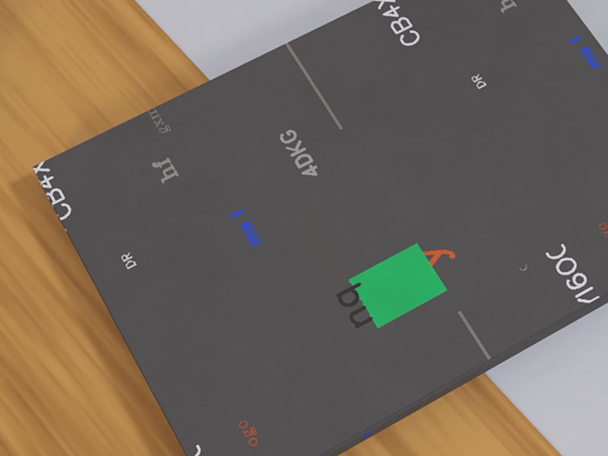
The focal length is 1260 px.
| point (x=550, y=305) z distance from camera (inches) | 14 |
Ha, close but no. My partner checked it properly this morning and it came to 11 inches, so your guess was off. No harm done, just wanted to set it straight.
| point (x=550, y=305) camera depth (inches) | 11 |
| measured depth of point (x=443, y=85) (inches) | 12 |
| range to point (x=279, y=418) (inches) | 11 |
